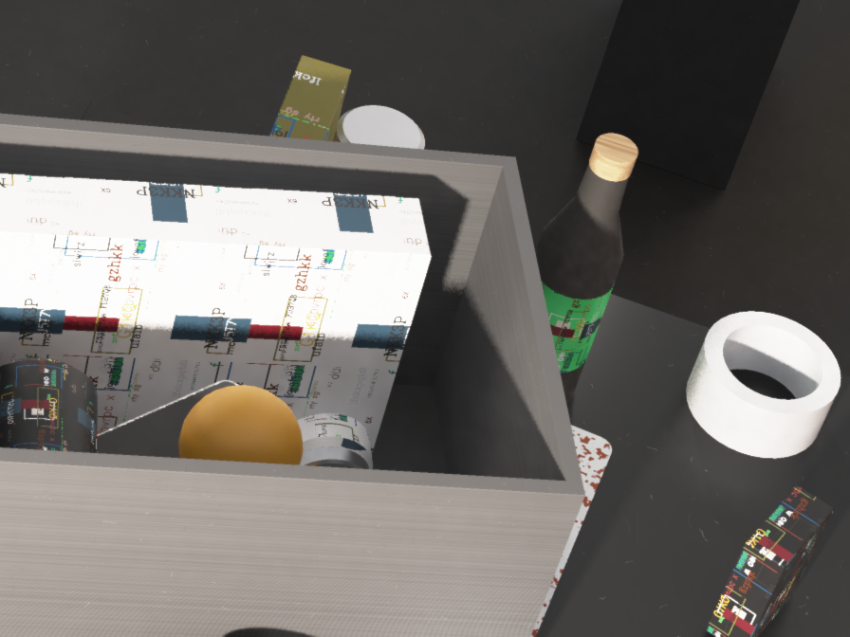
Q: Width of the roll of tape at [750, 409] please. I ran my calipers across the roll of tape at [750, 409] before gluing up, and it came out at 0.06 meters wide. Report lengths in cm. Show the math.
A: Actual span = 6.0 cm (given)
Answer: 6.0 cm
